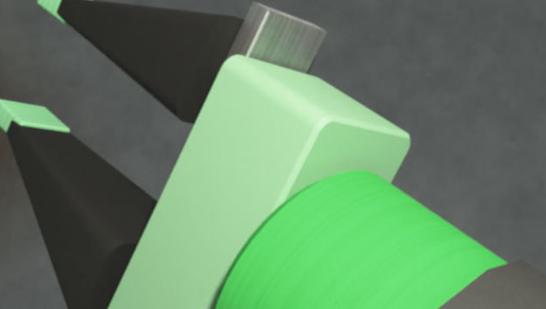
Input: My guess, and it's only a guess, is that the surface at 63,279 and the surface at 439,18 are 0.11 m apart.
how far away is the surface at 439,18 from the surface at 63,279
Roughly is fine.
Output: 1.29 m or so.
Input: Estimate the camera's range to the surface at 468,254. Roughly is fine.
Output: About 0.16 m.
